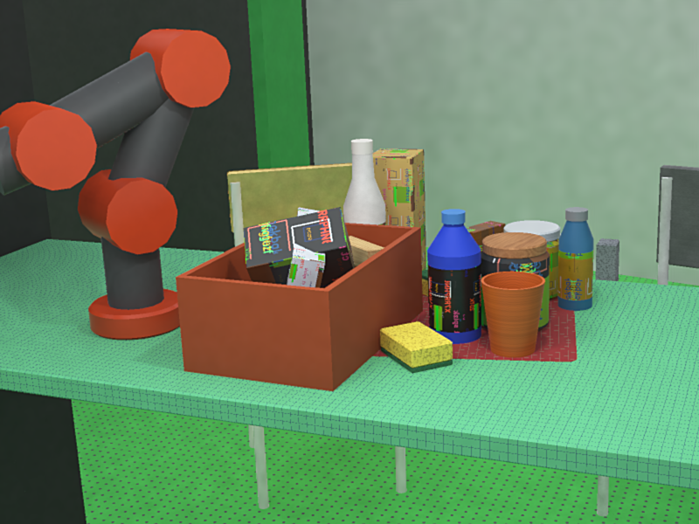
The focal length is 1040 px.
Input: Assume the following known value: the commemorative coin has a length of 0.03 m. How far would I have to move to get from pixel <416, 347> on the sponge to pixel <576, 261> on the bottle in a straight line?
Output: The distance from pixel <416, 347> on the sponge to pixel <576, 261> on the bottle is 0.3 m.
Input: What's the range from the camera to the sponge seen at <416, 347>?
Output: Measured from the camera, the sponge seen at <416, 347> is 1.23 m away.
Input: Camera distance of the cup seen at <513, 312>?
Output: The cup seen at <513, 312> has a depth from the camera of 1.24 m.
